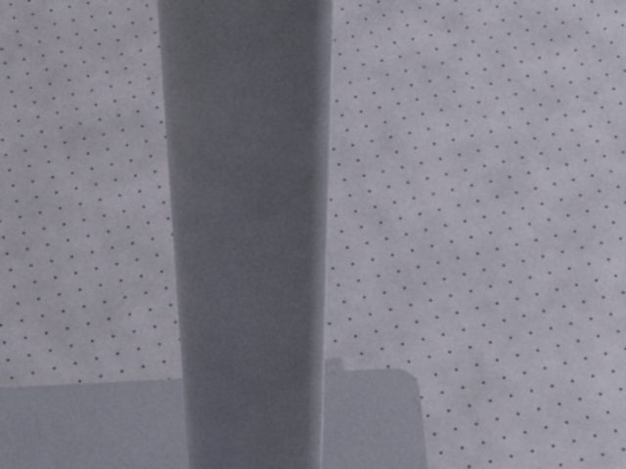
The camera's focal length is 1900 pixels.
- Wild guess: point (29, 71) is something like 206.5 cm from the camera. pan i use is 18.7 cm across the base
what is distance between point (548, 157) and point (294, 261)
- 156.6 cm
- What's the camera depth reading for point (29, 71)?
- 228.1 cm
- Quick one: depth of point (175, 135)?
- 63 cm
